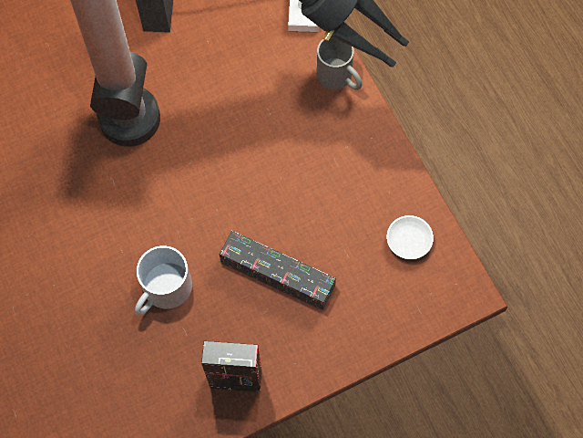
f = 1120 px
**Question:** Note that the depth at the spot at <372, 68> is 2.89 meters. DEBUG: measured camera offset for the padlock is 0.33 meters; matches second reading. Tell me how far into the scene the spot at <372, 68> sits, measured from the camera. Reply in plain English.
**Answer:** You said it's 2.89 meters.

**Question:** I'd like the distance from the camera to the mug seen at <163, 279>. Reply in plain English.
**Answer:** It's 1.94 meters away.

